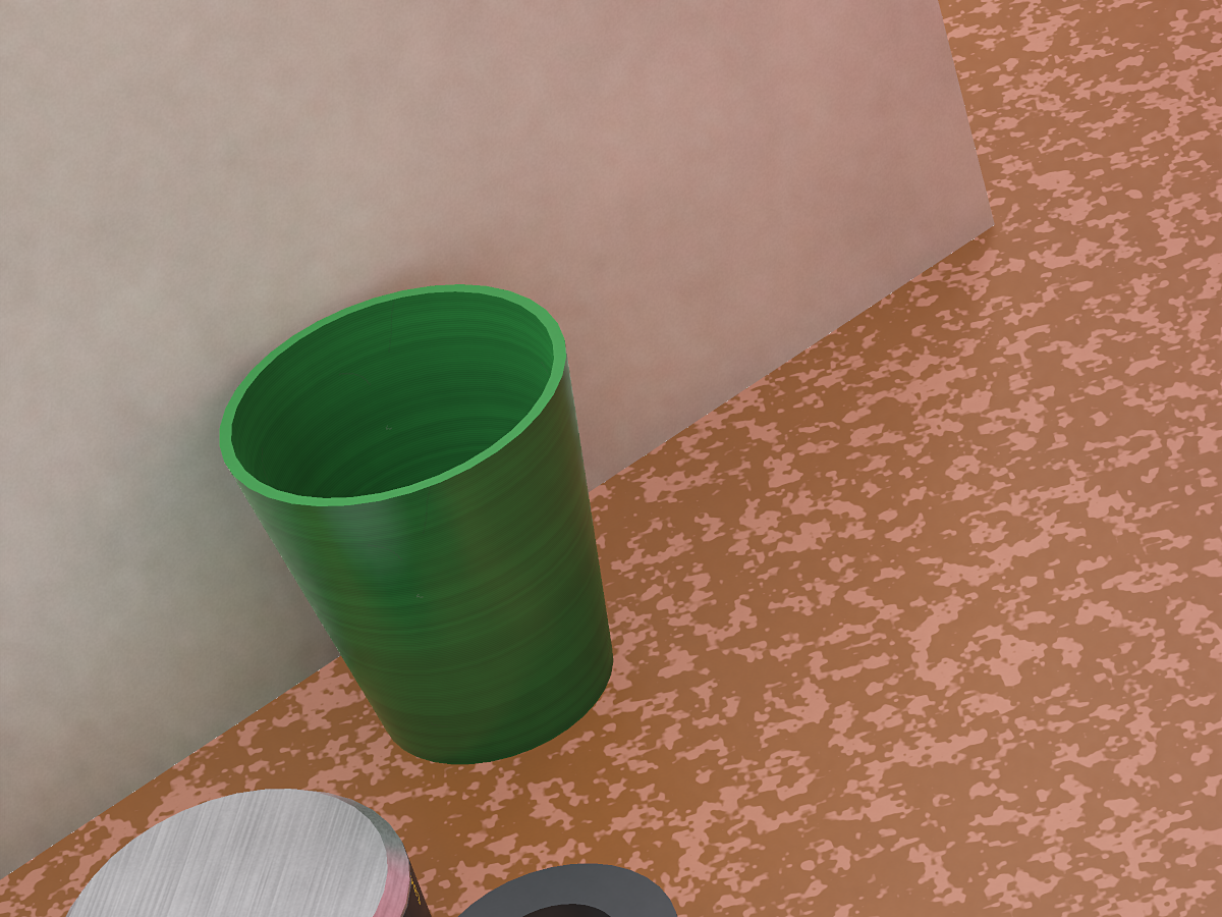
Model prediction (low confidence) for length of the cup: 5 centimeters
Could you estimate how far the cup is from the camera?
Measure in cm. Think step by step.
Actual span ≈ 11.6 cm
Opposite edges: (341, 310), (585, 715)
Span in the image = √((585 − 341)² + (715 − 310)²) = 473 px
Focal length ≈ 4250 px
Distance = focal length × actual span / span in the image = 4250 × 11.6 / 473 = 104.2 cm
